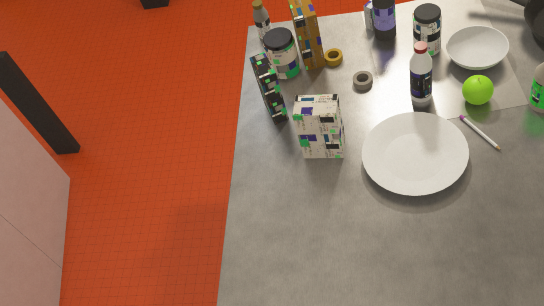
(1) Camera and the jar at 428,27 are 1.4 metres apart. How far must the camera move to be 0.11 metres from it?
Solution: 1.29 metres.
